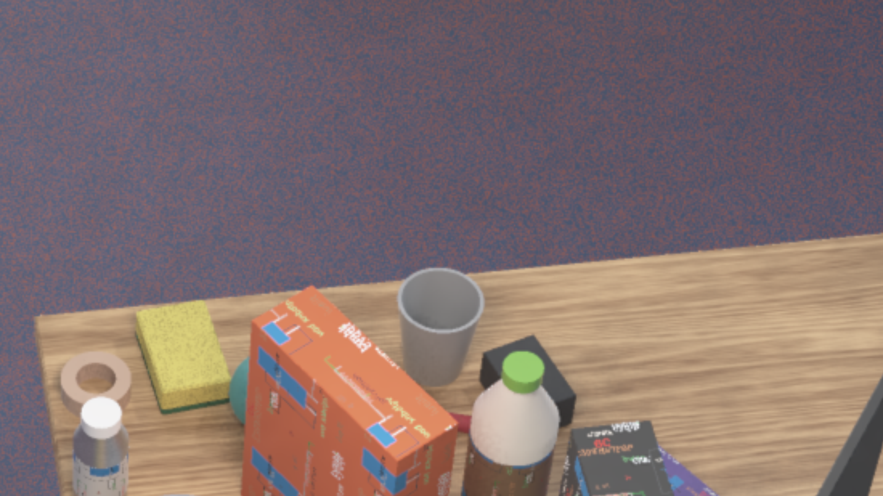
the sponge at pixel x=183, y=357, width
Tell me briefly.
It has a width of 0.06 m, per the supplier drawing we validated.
0.06 m
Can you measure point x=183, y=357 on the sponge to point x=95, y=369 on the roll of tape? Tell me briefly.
Straight line: 0.07 m.
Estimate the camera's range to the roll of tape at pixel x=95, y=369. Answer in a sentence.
That's 2.69 m.
